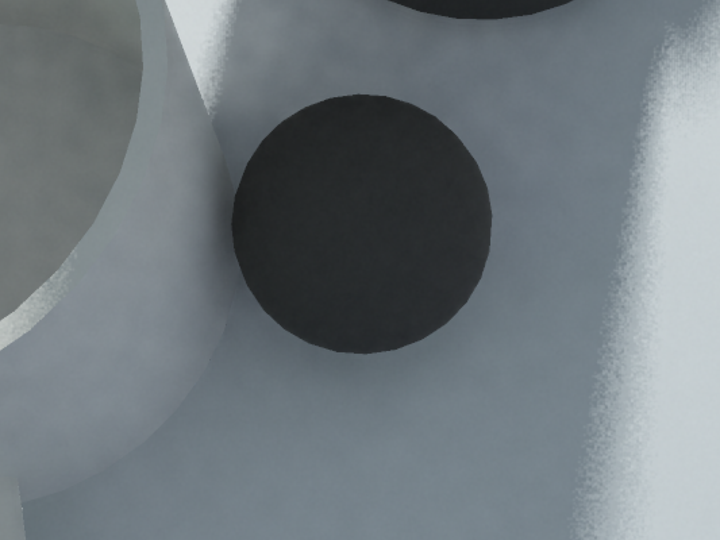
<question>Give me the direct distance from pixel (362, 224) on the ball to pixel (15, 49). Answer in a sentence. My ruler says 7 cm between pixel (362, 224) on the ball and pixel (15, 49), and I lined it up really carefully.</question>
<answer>The vector from pixel (362, 224) on the ball to pixel (15, 49) has a length of 7 cm.</answer>
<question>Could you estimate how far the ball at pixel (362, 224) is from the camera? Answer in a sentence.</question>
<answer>In camera coordinates, the ball at pixel (362, 224) has a depth of 19.7 cm.</answer>
